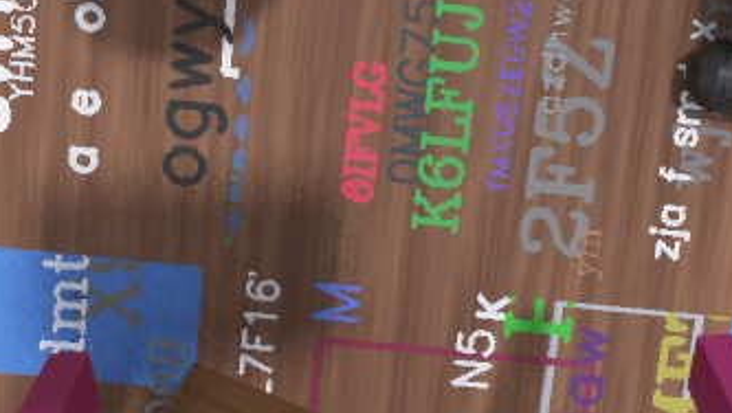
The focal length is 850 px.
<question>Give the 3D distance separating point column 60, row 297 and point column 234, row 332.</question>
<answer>4.4cm</answer>
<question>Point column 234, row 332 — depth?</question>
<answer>22cm</answer>
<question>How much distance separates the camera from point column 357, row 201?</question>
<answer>21.2cm</answer>
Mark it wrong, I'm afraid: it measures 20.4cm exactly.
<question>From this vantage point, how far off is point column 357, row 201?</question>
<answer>20.4cm</answer>
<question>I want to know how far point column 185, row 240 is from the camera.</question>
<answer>20.7cm</answer>
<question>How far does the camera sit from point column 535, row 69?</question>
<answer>19.6cm</answer>
